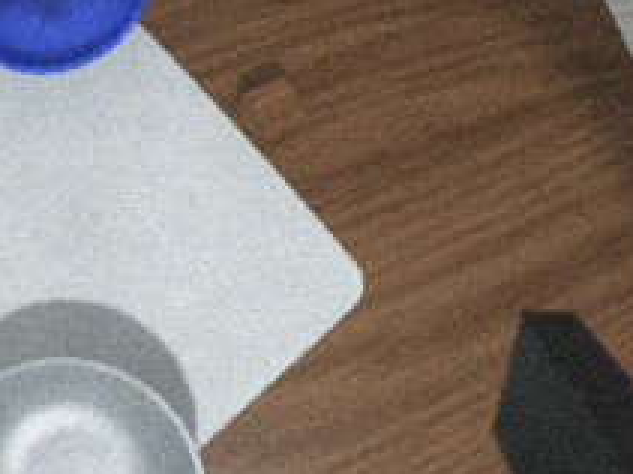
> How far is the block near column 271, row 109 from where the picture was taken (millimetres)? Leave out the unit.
315
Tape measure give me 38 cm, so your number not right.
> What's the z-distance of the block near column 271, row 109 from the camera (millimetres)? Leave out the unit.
380
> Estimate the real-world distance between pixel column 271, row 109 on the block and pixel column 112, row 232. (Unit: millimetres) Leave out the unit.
119
